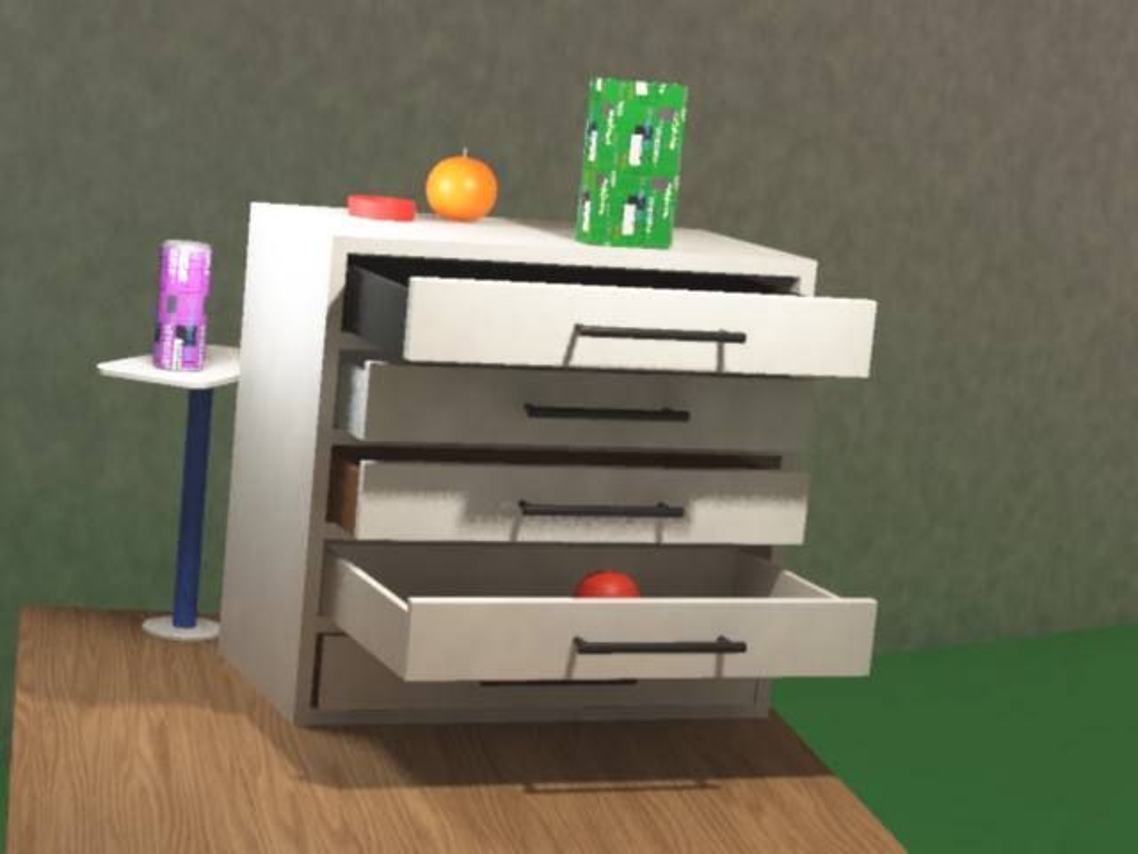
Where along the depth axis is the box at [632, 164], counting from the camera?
273 cm
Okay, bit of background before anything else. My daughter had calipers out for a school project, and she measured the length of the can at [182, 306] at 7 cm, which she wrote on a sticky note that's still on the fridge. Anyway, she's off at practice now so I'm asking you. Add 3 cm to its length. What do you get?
10 cm
